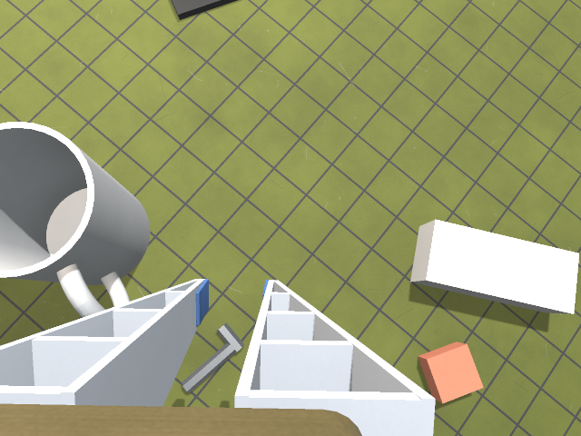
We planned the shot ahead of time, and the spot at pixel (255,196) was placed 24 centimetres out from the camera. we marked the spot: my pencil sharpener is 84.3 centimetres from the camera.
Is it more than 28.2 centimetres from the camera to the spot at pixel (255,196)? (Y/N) N
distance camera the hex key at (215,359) 21.8 centimetres
